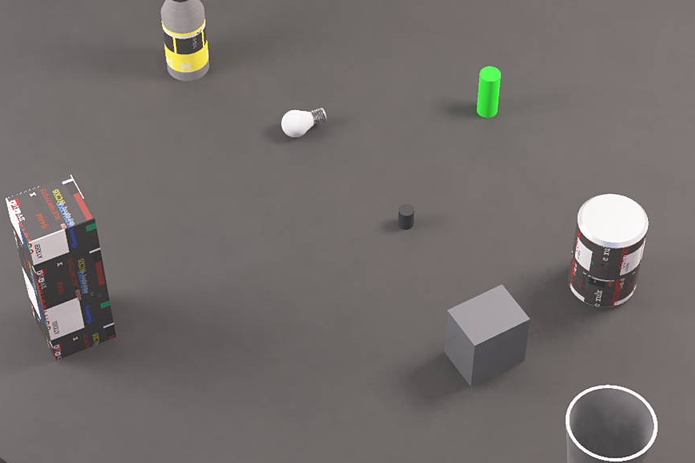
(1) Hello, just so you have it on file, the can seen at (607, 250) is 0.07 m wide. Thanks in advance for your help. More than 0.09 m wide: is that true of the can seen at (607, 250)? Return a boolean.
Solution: false
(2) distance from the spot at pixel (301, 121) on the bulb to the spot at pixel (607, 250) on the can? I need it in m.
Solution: 0.4 m
